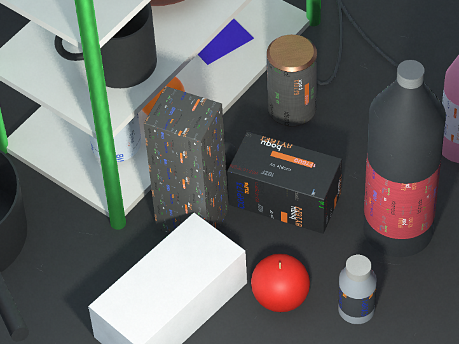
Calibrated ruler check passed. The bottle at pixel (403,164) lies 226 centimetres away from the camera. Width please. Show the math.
Distance from the camera ≈ 226.0 cm (given)
Edges: (367, 156), (441, 160)
Size in the image = √((441 - 367)² + (160 - 156)²) = 74 px
Focal length ≈ 1520 px
True size = distance from the camera · size in the image / focal length = 226.0 · 74 / 1520 = 11.0 cm
